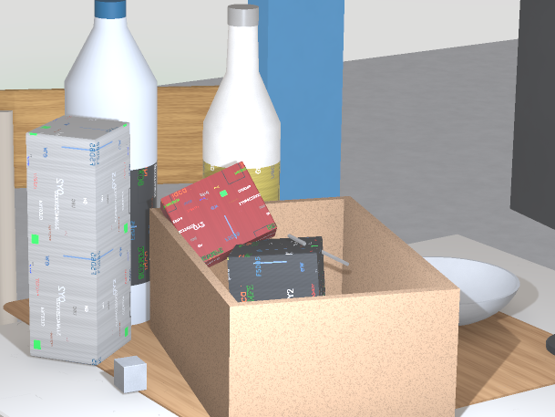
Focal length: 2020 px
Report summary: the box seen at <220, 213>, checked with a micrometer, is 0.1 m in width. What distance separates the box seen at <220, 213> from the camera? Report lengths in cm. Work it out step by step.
True size ≈ 10.0 cm (as stated)
Edge pixels: (182, 234), (260, 196)
Size in the image = √((260 - 182)² + (234 - 196)²) = 87 px
Depth = focal length · true size / size in the image = 2020 · 10.0 / 87 = 232.2 cm
